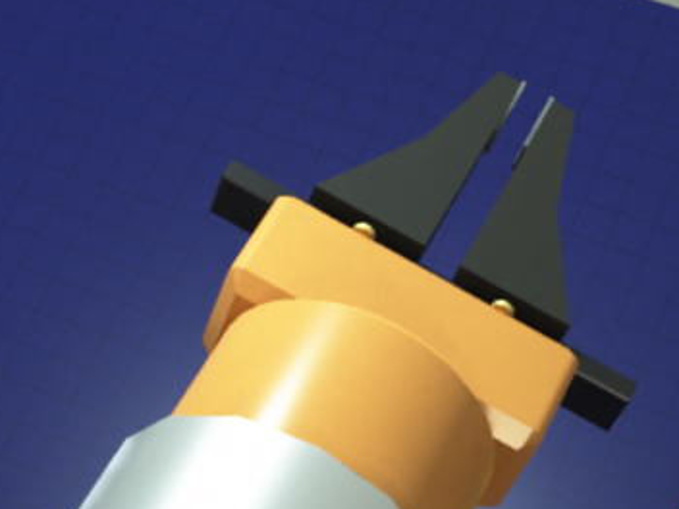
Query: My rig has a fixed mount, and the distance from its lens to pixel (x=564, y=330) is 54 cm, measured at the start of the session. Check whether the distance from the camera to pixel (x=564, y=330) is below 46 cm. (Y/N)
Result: N
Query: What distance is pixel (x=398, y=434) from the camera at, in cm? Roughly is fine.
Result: The distance between the lens and pixel (x=398, y=434) is 48 cm.
